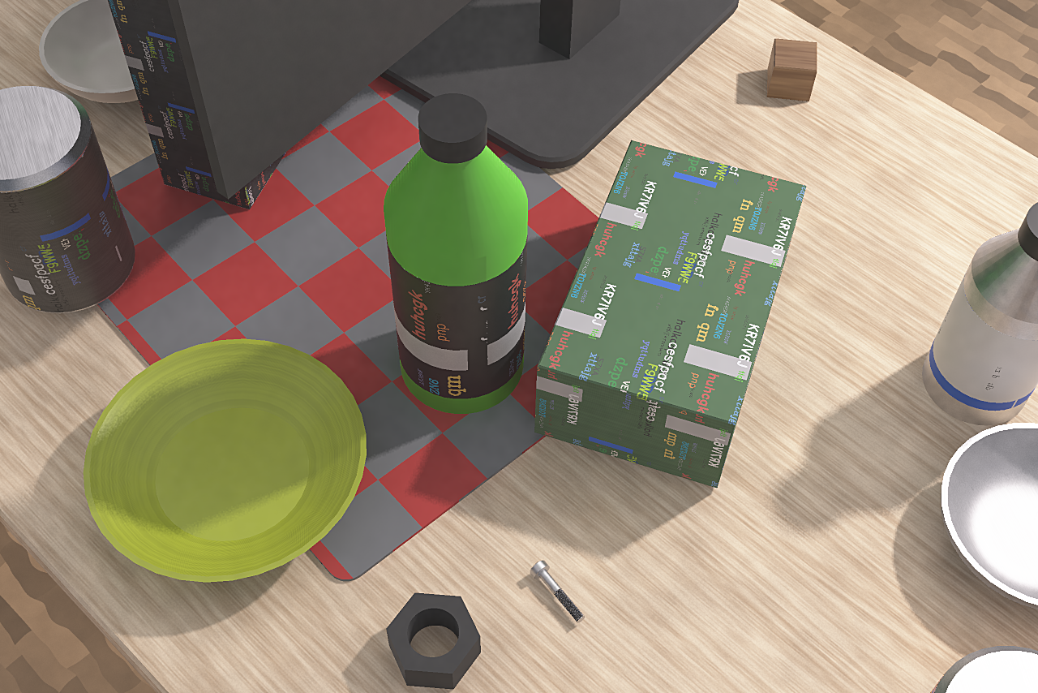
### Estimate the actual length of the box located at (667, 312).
17.4 cm

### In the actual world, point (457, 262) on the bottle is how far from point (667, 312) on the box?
12.5 cm

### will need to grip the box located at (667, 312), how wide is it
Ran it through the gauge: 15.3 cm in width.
15.3 cm

